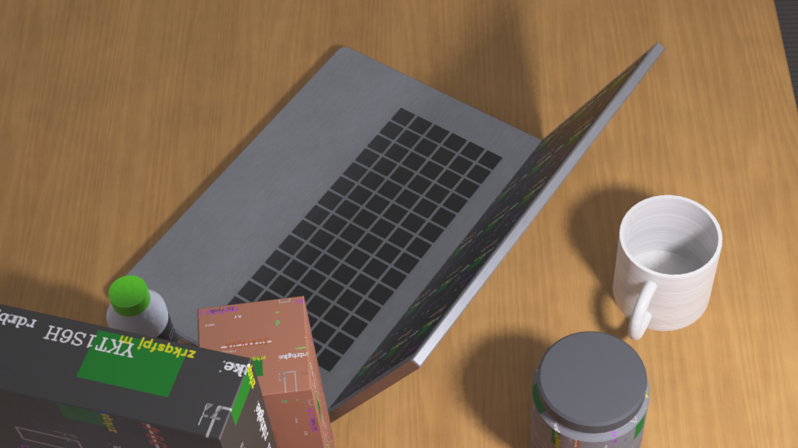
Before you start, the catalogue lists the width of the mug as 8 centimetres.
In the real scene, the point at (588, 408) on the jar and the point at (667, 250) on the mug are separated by 25 centimetres, point to point.
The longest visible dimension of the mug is 11 centimetres.
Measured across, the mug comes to 8 centimetres.
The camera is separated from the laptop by 125 centimetres.
